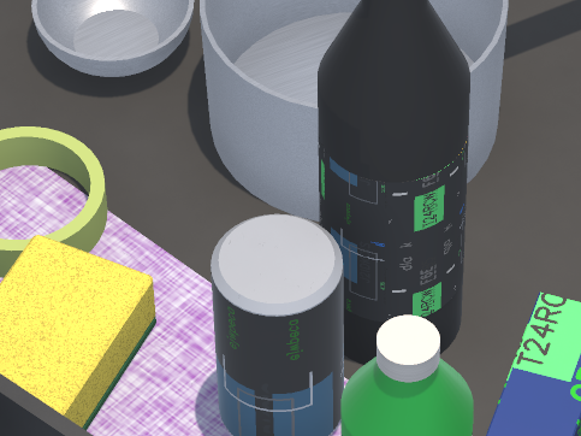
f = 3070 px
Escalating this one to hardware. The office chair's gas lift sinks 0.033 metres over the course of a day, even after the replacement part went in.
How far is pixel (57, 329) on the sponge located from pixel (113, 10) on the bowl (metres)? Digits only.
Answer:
0.3
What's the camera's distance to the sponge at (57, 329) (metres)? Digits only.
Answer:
1.6
